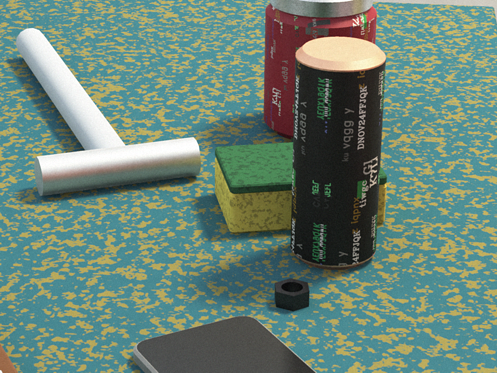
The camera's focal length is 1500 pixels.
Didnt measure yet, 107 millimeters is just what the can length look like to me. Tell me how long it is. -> About 140 millimeters.
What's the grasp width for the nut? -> About 20 millimeters.
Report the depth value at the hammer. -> About 1042 millimeters.
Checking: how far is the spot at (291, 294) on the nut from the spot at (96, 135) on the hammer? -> About 245 millimeters.
